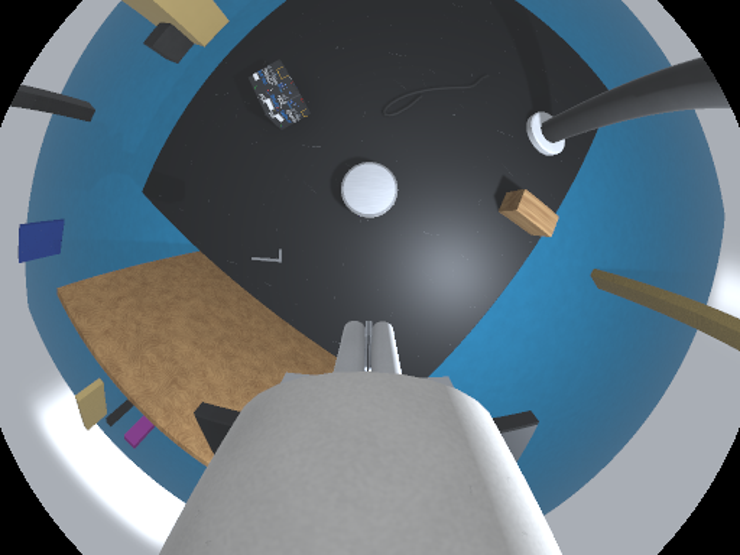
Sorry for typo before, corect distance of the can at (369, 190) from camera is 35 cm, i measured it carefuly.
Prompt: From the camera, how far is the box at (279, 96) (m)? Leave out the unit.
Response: 0.282

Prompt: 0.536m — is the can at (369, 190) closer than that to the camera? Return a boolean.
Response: True

